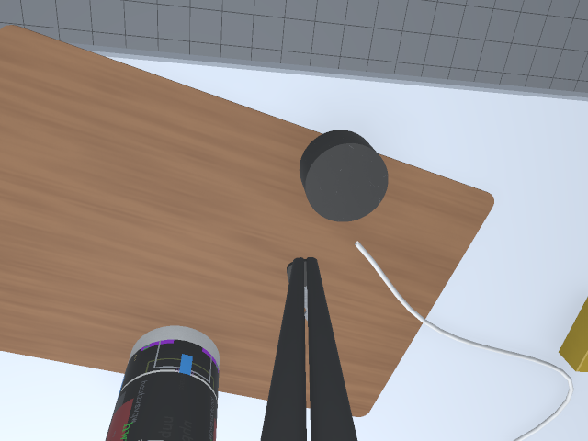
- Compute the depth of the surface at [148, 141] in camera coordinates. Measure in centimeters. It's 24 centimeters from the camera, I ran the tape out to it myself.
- 24 centimeters
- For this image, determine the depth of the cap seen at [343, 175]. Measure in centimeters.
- 23.4 centimeters
